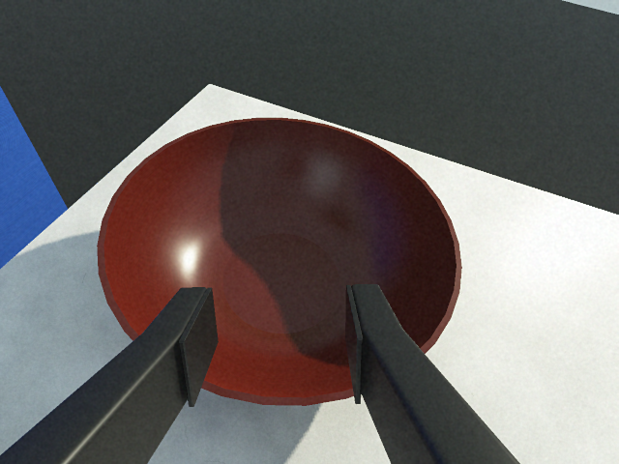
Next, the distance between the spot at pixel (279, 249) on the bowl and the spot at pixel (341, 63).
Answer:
Straight-line distance, the spot at pixel (279, 249) on the bowl to the spot at pixel (341, 63): 2266 mm.
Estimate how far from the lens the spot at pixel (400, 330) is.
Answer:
The spot at pixel (400, 330) has a depth from the camera of 92 mm.
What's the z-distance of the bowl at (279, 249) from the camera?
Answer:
The distance from the camera to the bowl at (279, 249) is 263 mm.
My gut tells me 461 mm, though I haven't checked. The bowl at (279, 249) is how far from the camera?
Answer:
Measured from the camera, the bowl at (279, 249) is 263 mm away.
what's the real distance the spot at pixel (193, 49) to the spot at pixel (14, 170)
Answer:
A straight line from the spot at pixel (193, 49) to the spot at pixel (14, 170) would be 1832 mm long.
